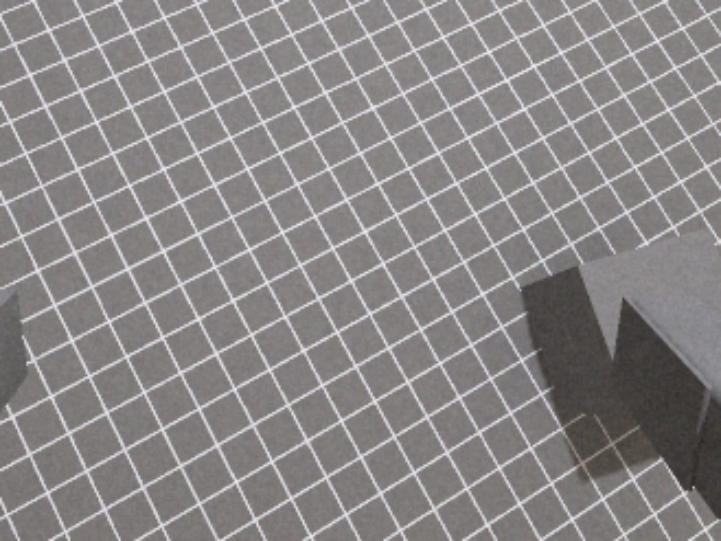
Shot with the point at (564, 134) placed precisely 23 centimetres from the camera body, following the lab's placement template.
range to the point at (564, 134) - 23 centimetres.
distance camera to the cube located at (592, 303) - 18.2 centimetres.
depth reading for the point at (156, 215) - 20.3 centimetres.
